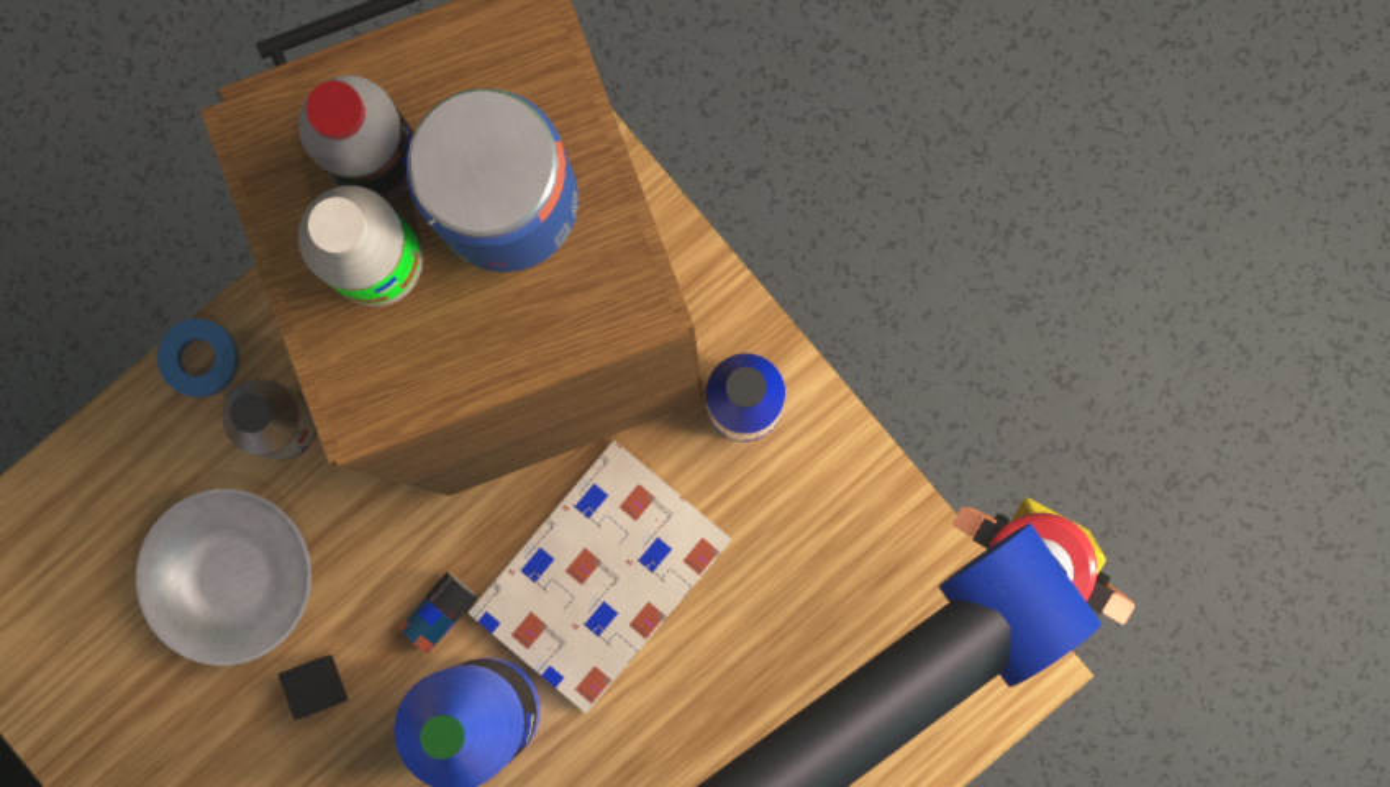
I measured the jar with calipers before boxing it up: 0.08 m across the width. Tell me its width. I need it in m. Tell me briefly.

0.08 m

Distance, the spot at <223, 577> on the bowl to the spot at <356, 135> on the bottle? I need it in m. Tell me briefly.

Straight line: 0.74 m.

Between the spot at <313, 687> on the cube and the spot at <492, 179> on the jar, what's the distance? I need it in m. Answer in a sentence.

It comes to 0.73 m.

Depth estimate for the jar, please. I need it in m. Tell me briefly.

Depth: 1.23 m.

